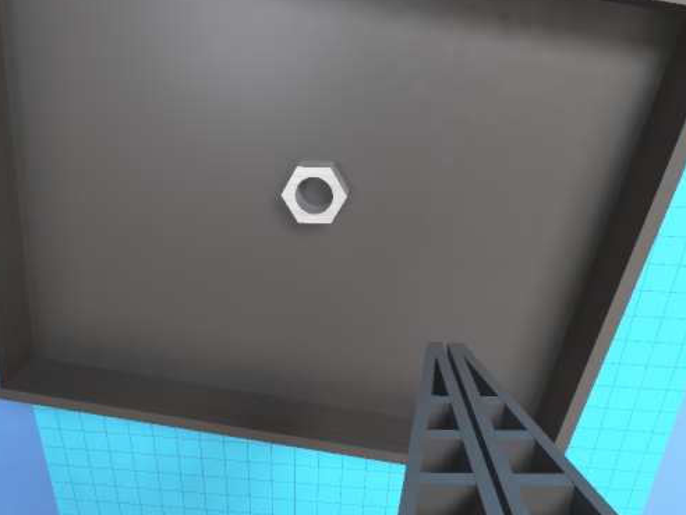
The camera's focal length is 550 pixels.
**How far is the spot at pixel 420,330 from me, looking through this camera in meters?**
approx. 0.213 m

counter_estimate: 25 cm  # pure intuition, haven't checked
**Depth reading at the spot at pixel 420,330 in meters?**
approx. 0.213 m

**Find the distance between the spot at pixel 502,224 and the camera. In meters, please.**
approx. 0.195 m

